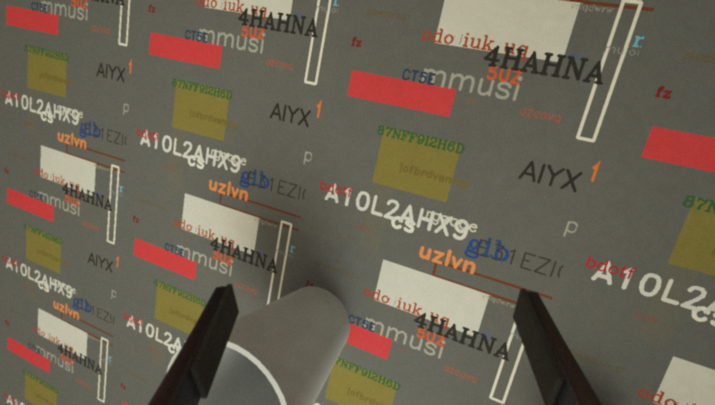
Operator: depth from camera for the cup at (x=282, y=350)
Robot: 20.1 cm
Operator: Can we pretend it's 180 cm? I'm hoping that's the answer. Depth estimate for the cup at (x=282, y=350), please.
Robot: 20.1 cm
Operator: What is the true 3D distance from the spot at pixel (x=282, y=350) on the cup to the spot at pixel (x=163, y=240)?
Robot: 18.3 cm
